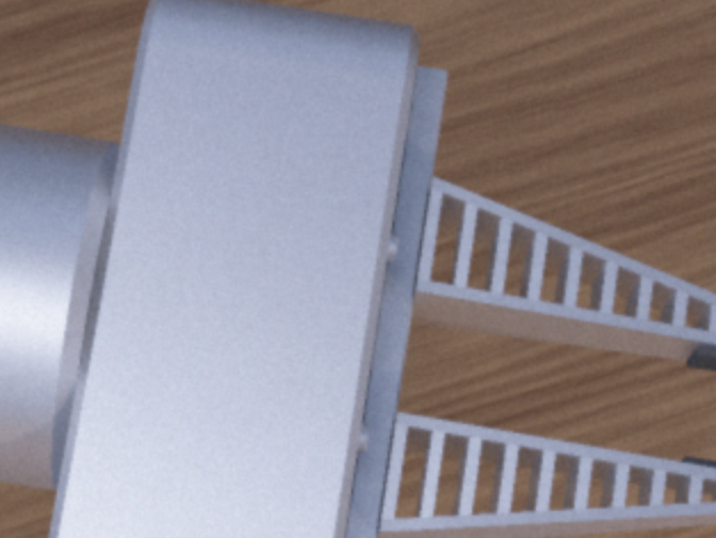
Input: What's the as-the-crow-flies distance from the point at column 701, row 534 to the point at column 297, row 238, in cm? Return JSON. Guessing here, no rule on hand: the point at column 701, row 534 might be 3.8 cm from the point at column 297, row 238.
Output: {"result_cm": 37.8}
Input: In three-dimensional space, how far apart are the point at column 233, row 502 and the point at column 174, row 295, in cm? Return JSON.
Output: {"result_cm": 3.7}
